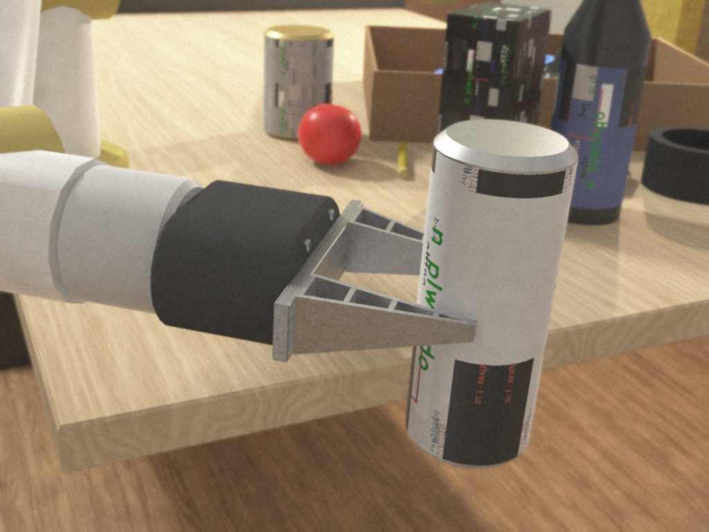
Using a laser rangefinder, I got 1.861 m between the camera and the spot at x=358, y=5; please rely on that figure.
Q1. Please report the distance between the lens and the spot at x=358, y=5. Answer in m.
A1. 1.861

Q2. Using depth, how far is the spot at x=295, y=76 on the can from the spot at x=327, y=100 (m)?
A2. 0.047

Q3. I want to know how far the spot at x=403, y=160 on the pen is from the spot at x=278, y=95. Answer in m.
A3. 0.158

